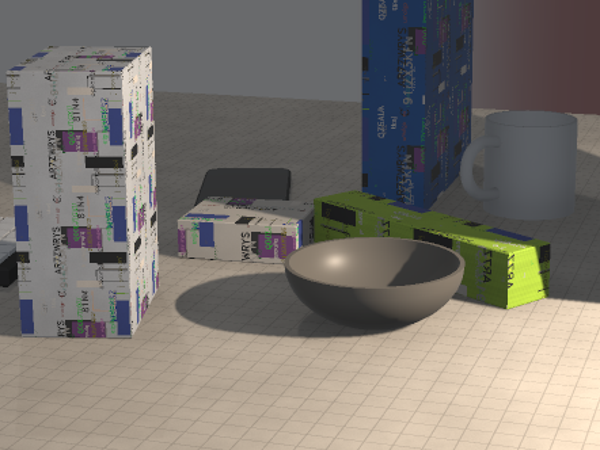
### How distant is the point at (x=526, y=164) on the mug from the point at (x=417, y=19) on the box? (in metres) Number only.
0.144

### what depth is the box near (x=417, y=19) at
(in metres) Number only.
1.116

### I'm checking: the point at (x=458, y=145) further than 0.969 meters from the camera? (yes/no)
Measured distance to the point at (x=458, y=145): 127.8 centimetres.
Yes.

